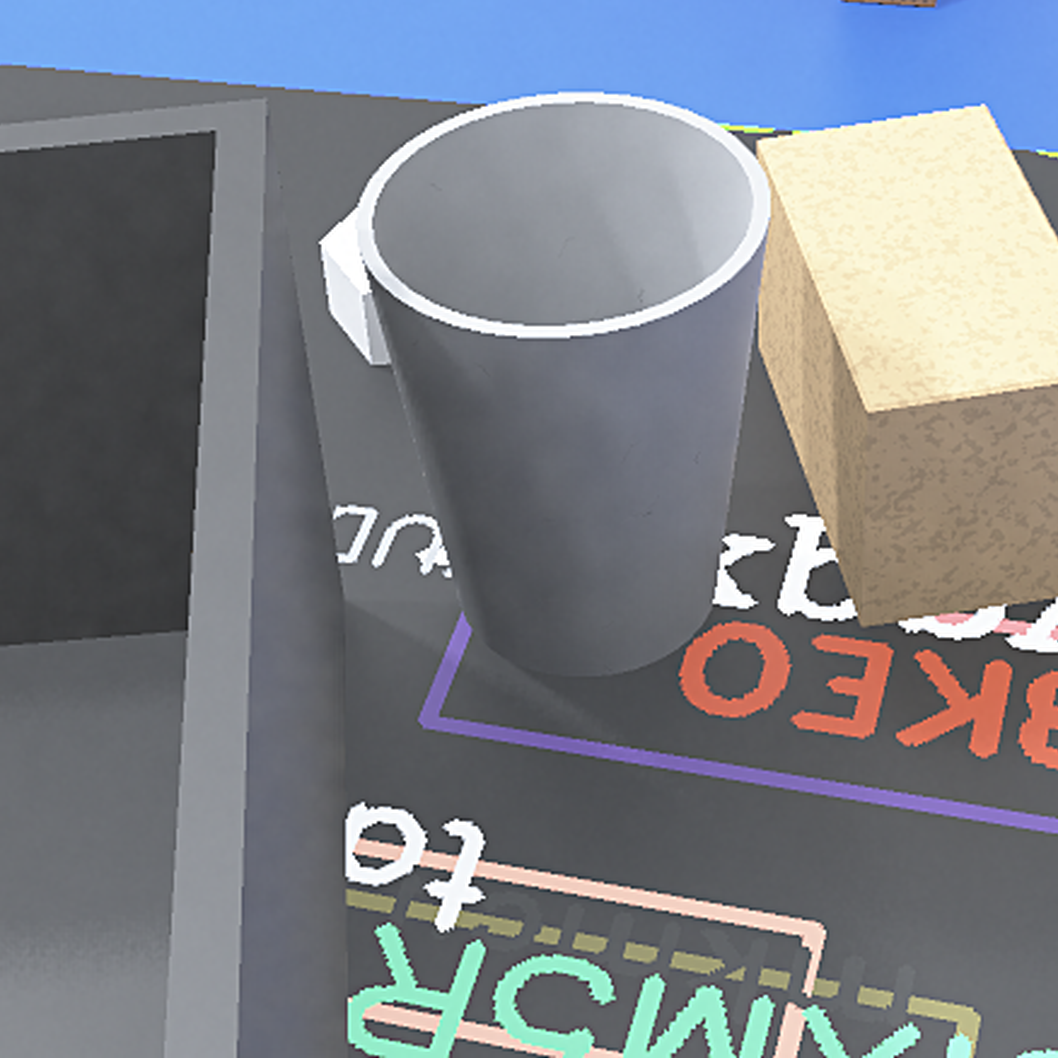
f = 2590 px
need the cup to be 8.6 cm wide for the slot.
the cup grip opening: 6.3 cm
